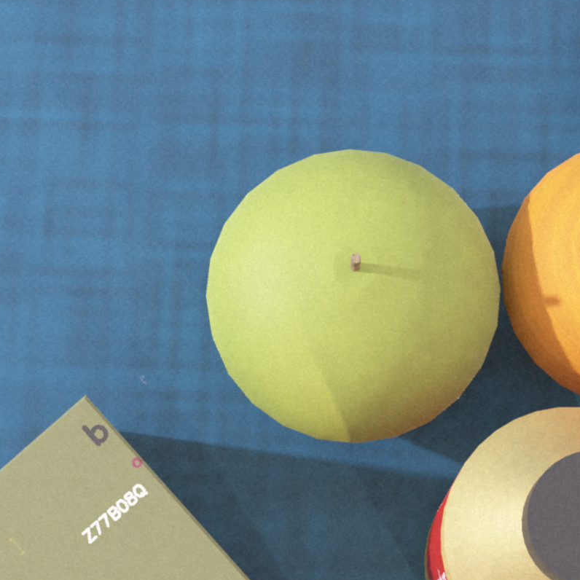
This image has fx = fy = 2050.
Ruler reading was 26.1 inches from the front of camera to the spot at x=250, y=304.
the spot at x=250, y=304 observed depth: 26.1 inches.
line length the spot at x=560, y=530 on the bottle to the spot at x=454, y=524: 2.1 inches.
